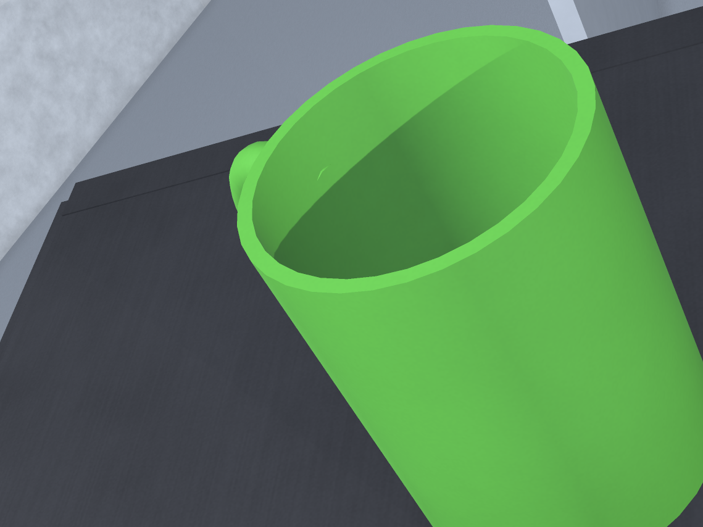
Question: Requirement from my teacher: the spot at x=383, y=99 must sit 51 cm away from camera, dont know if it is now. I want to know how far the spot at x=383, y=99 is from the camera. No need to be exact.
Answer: 24 cm

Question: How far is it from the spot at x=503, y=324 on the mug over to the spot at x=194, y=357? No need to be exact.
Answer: 16 cm

